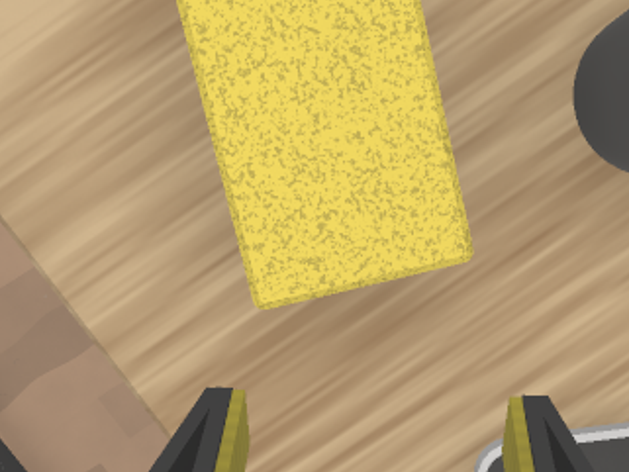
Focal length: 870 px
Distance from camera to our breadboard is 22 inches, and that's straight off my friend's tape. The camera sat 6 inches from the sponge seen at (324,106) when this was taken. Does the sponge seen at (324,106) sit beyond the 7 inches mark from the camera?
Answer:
no
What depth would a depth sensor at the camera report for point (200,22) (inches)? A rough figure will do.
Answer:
6
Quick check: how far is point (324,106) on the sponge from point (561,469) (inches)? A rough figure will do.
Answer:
3
